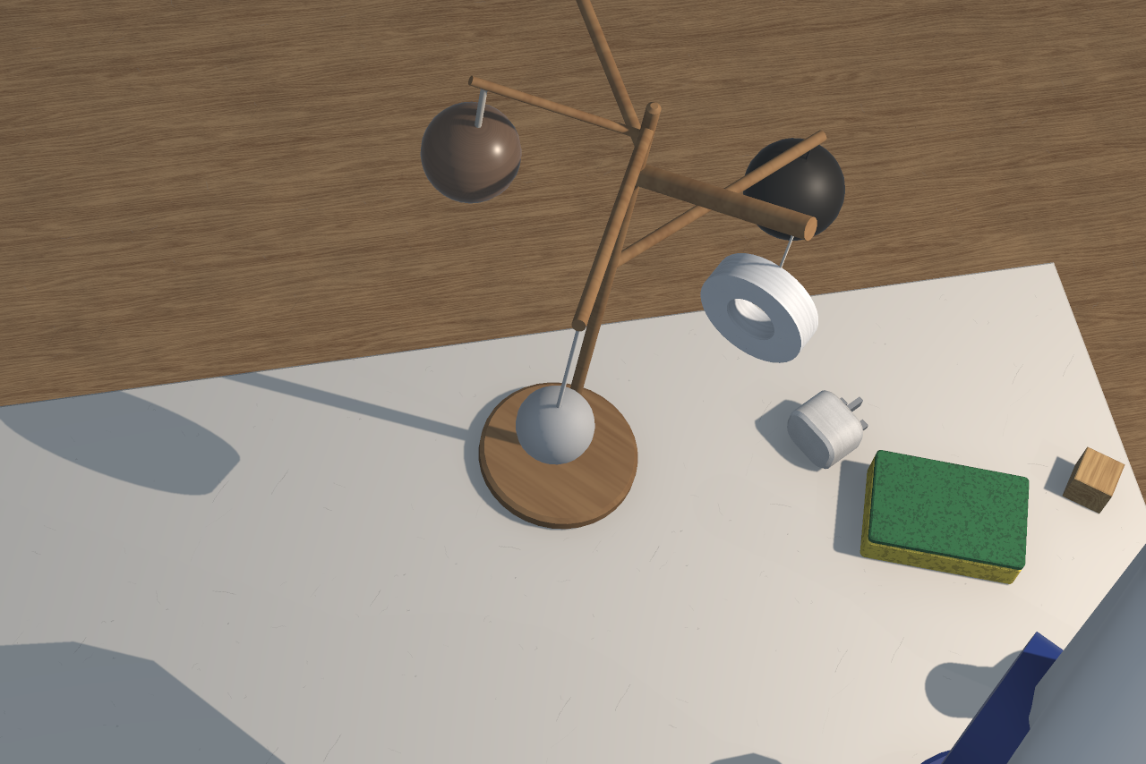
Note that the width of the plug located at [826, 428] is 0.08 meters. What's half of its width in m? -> 0.04 meters
